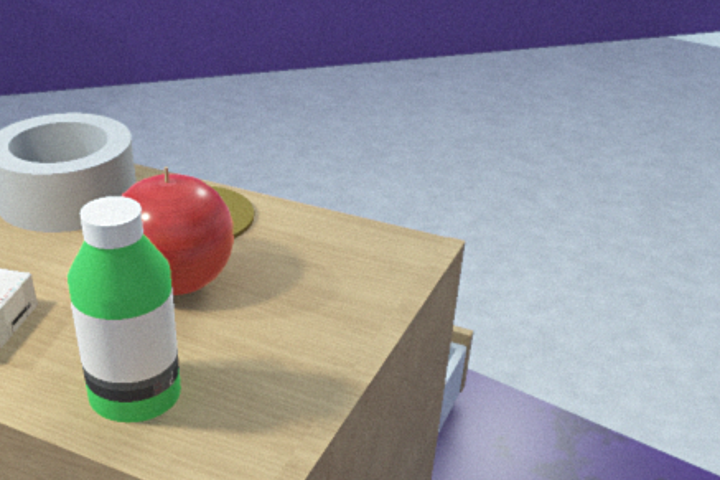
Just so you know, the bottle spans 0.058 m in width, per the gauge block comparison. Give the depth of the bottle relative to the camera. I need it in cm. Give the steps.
Real span = 5.8 cm (as stated)
Edge pixels: (75, 317), (172, 301)
Span in pixels = √((172 - 75)² + (317 - 301)²) = 98 px
Focal length ≈ 880 px
Depth = focal length · real span / span in pixels = 880 · 5.8 / 98 = 52.1 cm
